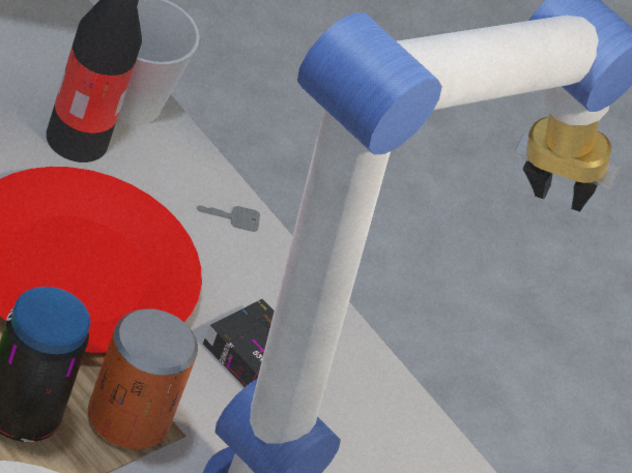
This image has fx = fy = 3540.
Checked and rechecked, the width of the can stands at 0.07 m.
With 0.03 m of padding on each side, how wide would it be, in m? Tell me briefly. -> That would be 0.13 m.
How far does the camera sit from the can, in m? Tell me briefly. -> The camera sees the can at a depth of 2.9 m.
